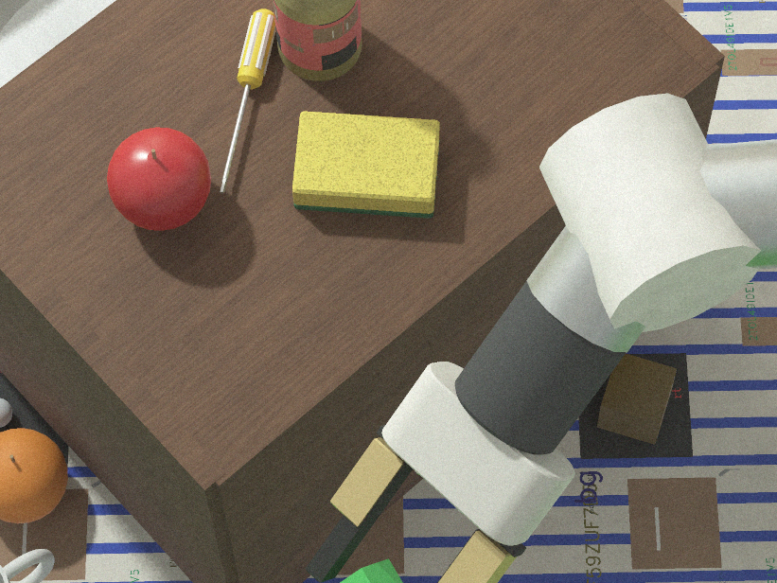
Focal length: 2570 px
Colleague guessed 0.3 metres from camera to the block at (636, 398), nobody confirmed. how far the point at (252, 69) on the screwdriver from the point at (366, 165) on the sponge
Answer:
0.1 metres
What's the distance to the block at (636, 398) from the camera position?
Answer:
1.9 metres
